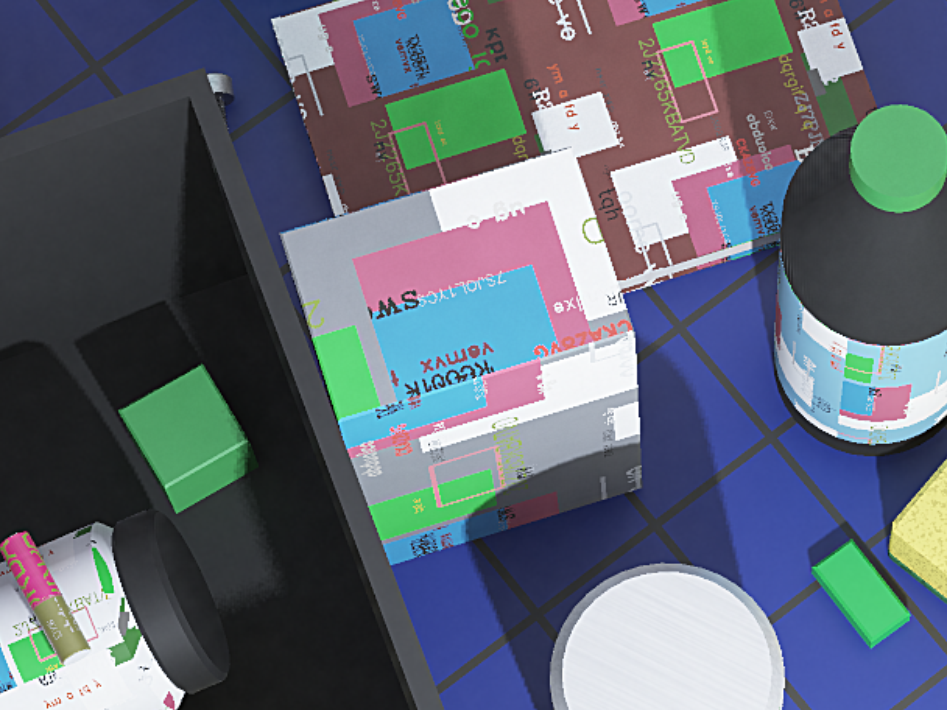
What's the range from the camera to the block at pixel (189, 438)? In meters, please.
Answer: 1.34 m
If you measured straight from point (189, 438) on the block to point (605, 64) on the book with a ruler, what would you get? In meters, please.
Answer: 0.2 m
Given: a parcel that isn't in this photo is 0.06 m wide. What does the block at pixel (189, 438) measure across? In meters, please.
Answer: 0.03 m
